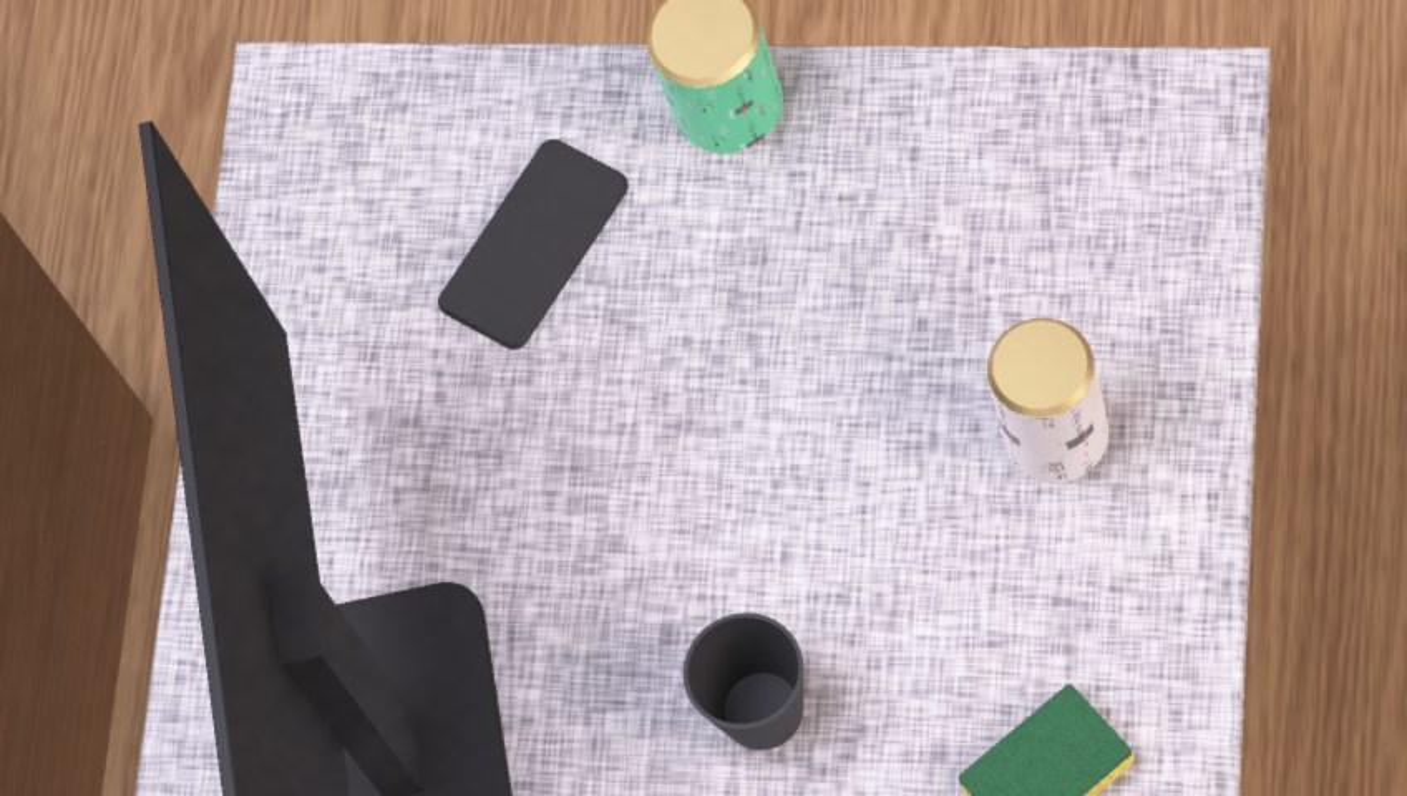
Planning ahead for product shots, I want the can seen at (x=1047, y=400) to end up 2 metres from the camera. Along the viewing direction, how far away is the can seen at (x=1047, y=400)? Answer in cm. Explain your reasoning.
Actual span ~ 6.5 cm
Edges: (997, 414), (1099, 386)
Span in the image = sqrt((1099 - 997)**2 + (414 - 386)**2) = 106 px
Focal length ~ 4510 px
Distance = focal length * actual span / span in the image = 4510 * 6.5 / 106 = 276.6 cm
